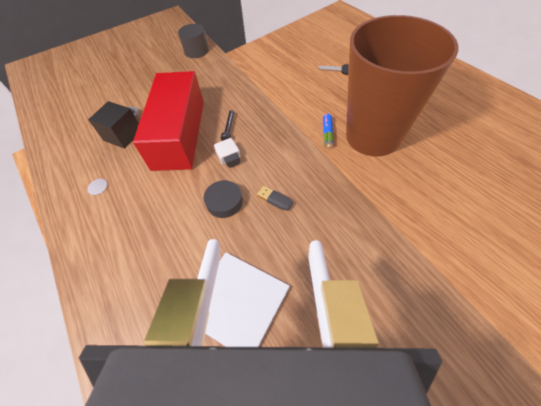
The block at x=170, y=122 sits 30 centimeters from the camera.
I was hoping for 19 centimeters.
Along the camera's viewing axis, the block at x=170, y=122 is 30 centimeters out.
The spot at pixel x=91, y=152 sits 35 centimeters from the camera.
